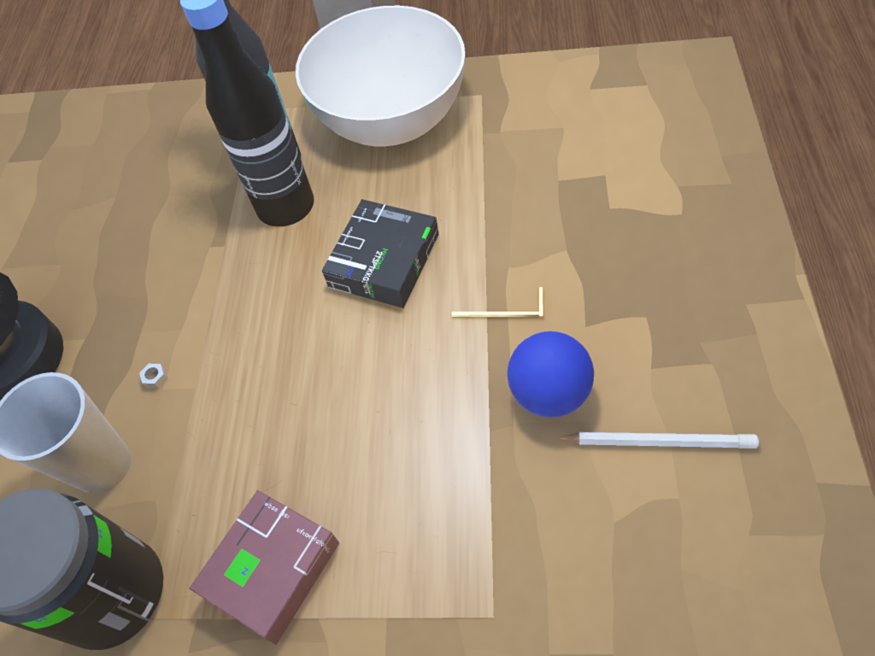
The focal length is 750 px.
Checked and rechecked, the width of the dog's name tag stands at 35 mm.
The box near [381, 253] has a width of 81 mm.
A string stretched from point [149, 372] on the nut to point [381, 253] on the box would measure 228 mm.
